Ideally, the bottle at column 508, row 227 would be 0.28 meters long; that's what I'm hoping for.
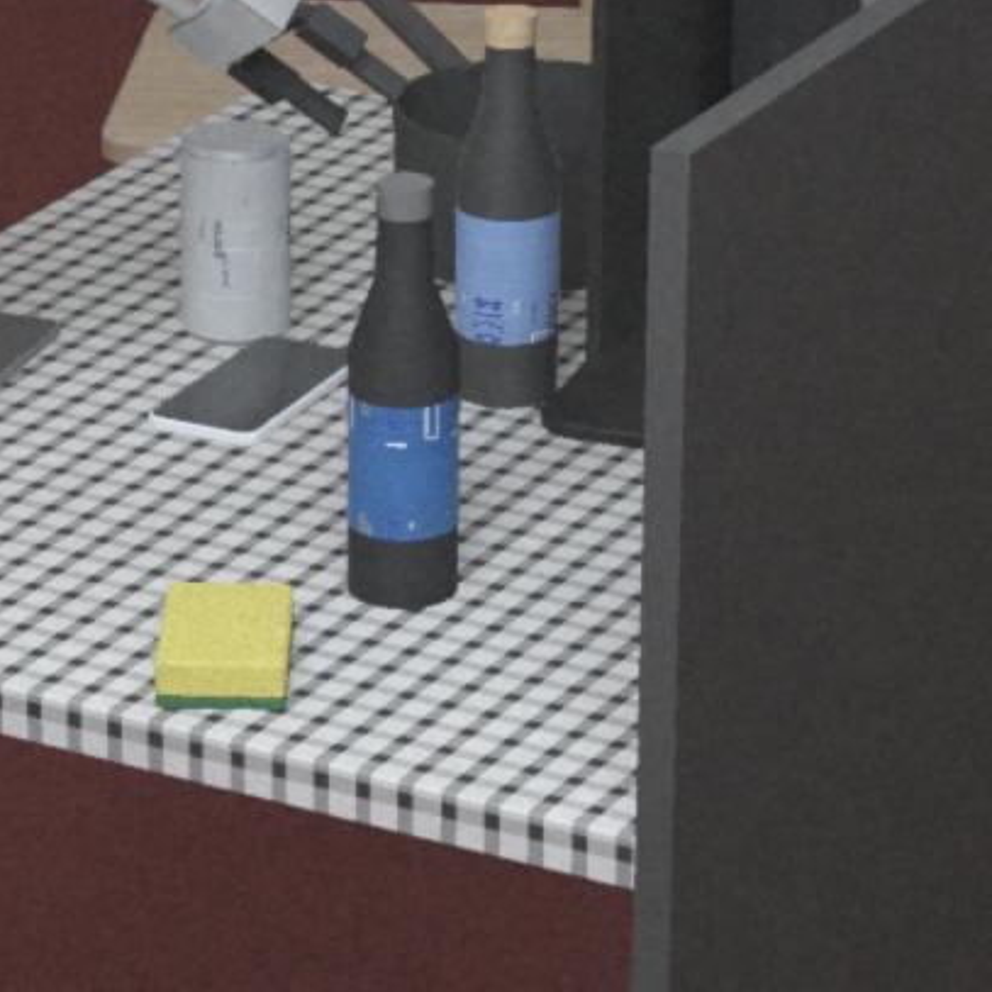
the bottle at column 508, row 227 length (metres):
0.24
